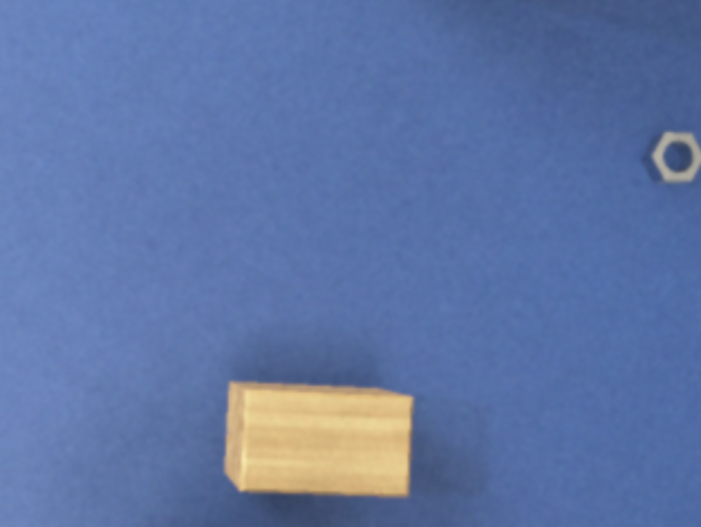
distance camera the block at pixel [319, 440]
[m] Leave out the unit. 0.253
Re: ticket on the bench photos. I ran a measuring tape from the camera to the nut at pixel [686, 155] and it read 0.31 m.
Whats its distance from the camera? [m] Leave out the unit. 0.31
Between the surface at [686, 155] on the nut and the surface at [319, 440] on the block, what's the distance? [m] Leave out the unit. 0.134
